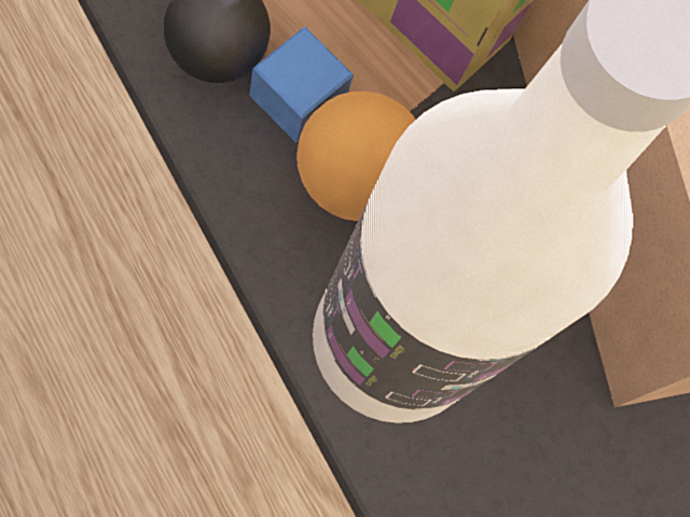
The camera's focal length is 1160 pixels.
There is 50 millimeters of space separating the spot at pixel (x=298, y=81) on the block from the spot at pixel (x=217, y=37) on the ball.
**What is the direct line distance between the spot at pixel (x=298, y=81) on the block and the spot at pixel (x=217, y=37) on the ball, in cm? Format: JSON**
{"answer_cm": 5}

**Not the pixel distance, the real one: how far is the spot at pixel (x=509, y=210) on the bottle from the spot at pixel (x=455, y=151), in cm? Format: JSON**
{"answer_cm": 3}

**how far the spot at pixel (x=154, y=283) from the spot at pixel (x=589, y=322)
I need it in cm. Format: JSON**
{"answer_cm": 120.7}

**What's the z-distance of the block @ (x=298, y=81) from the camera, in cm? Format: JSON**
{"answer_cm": 62.9}

